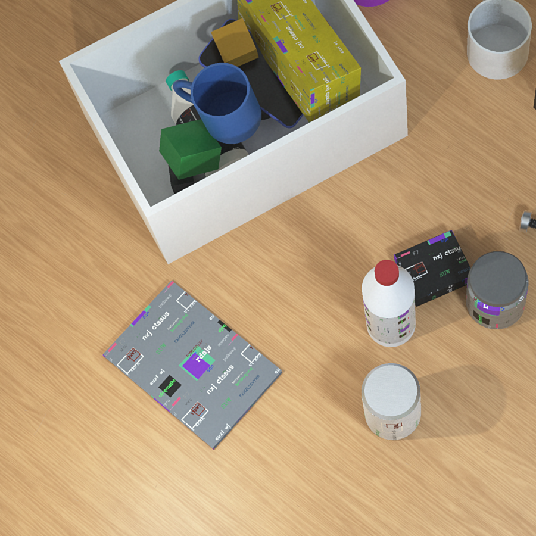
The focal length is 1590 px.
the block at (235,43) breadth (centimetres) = 5
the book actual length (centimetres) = 20
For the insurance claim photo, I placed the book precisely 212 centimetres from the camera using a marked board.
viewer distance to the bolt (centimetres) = 216
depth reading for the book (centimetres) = 212
